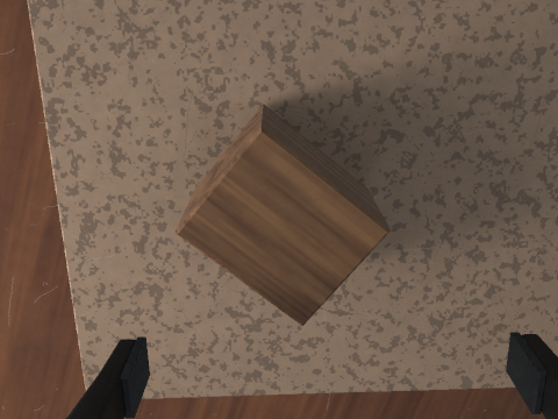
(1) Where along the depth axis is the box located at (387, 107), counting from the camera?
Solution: About 19.2 centimeters
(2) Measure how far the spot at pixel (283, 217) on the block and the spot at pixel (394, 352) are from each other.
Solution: About 8.9 centimeters
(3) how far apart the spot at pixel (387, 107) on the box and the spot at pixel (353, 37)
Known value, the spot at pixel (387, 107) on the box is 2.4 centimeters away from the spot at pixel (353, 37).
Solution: 2.4 centimeters
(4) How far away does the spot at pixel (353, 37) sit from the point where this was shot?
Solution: About 18.2 centimeters
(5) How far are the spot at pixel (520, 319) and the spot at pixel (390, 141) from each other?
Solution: About 8.1 centimeters
